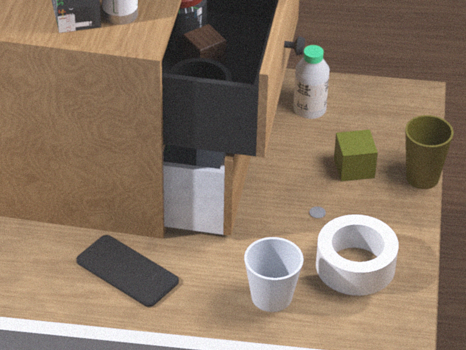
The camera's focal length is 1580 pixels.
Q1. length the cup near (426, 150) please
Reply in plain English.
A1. About 11cm, I think.

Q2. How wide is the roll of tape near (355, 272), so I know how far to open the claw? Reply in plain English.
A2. Close to 11cm.

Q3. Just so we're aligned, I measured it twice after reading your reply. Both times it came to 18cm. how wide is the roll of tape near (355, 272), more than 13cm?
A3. yes

